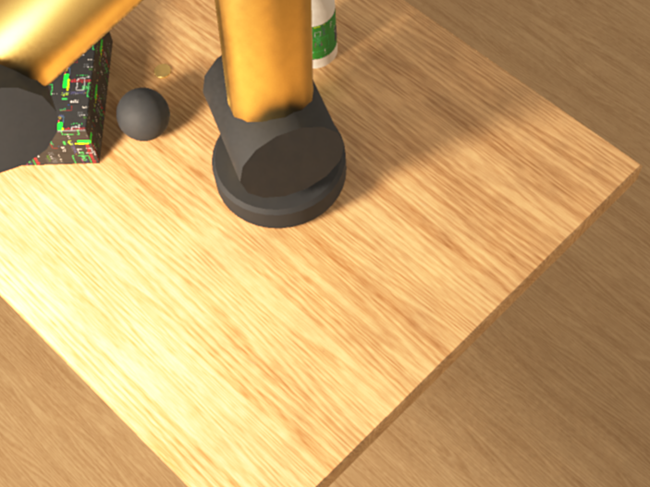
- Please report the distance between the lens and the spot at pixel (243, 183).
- 1032 millimetres
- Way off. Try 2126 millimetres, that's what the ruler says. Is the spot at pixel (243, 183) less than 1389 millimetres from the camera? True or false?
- false
